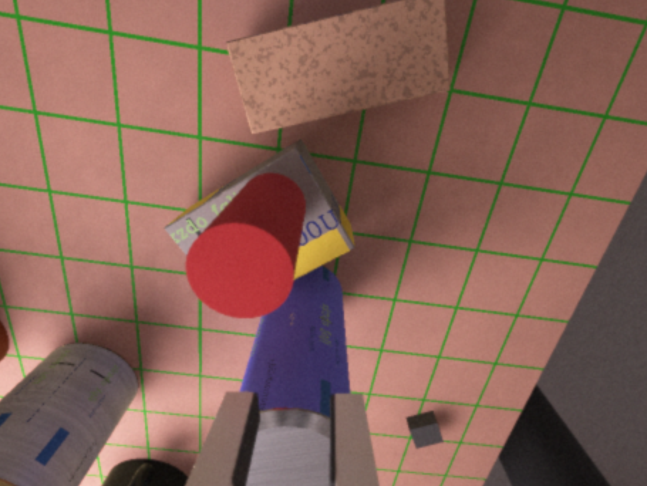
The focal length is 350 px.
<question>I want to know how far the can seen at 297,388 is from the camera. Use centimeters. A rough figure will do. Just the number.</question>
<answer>14</answer>
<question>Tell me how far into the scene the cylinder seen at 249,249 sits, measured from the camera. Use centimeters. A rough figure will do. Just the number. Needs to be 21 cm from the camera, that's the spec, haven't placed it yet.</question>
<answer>11</answer>
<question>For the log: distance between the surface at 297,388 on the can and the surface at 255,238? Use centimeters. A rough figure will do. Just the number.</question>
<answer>7</answer>
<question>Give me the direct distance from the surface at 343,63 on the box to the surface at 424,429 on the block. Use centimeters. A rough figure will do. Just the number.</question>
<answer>29</answer>
